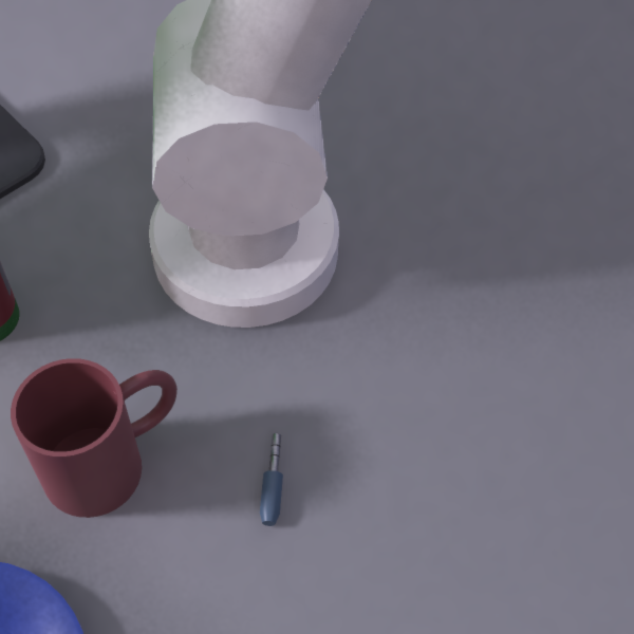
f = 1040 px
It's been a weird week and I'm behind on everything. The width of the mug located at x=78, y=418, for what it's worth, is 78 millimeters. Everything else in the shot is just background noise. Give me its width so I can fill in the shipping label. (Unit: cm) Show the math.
Actual size ≈ 7.8 cm (from the question)
No estimate is needed, so the answer is 7.8 cm.
